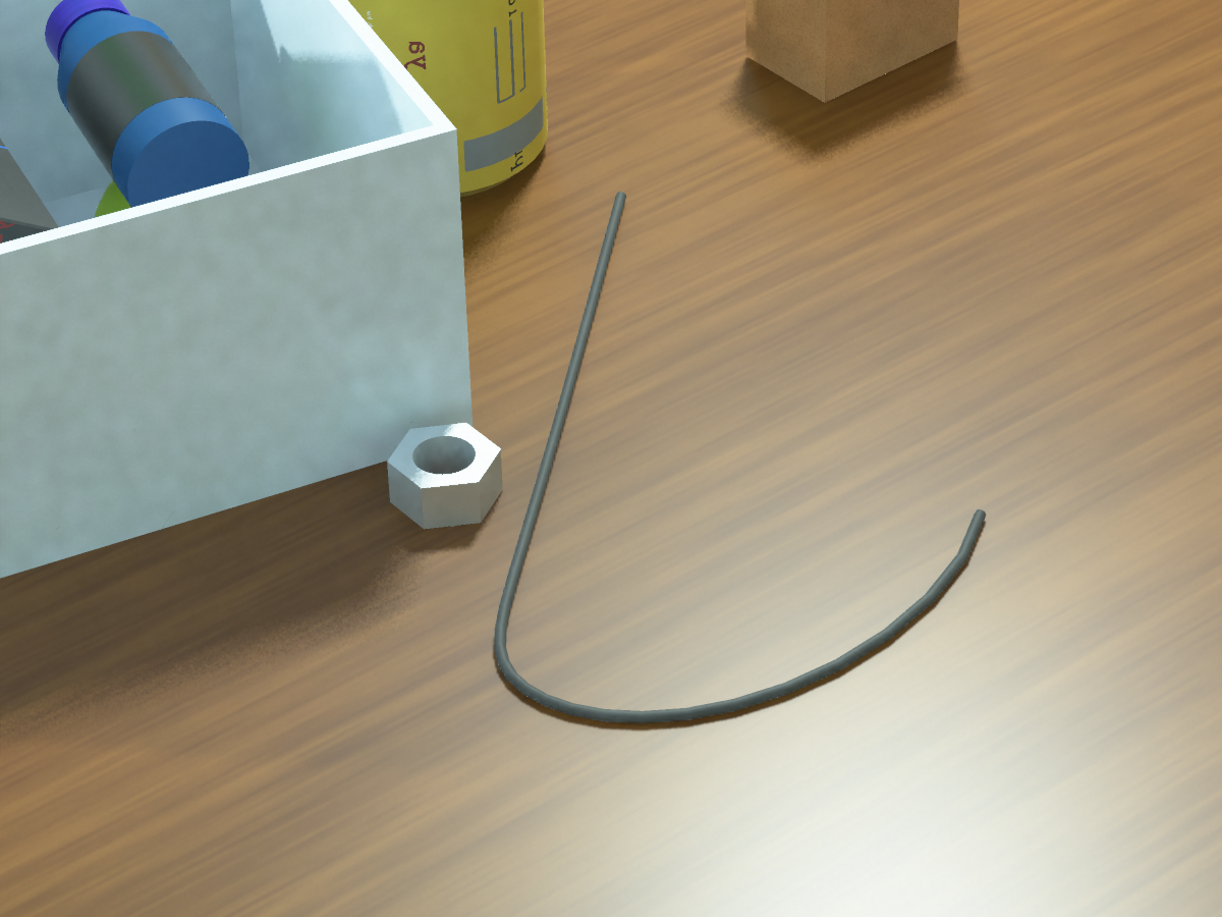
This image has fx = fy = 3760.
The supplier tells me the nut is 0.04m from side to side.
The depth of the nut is 1.32m.
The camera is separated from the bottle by 1.34m.
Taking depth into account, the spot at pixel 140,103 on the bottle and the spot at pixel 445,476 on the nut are 0.17m apart.
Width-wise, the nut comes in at 0.04m.
